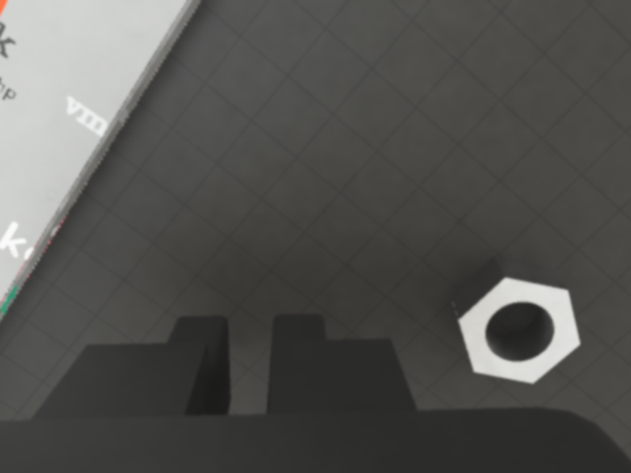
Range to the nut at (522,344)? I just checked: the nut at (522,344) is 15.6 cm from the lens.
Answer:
15.6 cm
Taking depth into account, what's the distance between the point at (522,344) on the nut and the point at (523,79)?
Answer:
6.1 cm
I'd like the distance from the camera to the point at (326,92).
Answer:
14.3 cm
